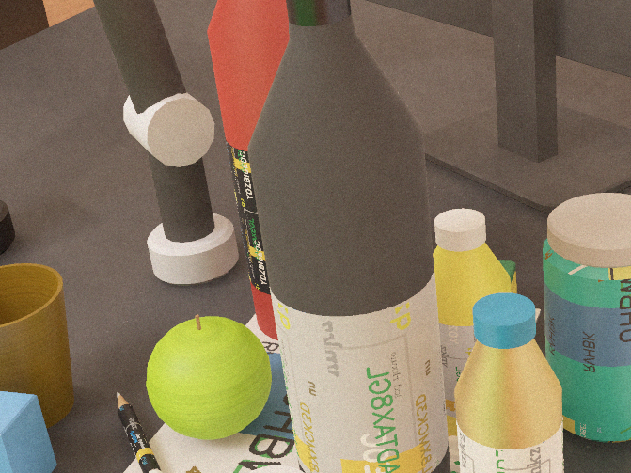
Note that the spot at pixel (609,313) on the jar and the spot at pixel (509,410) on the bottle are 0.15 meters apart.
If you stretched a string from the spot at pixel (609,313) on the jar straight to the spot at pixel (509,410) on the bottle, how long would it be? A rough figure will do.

0.15 meters

